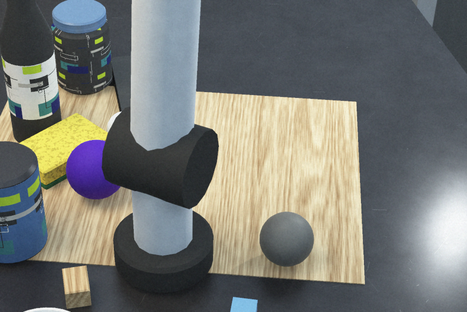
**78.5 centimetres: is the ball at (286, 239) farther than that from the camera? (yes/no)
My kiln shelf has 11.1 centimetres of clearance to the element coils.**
Yes.

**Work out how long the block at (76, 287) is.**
Approximately 4 centimetres.

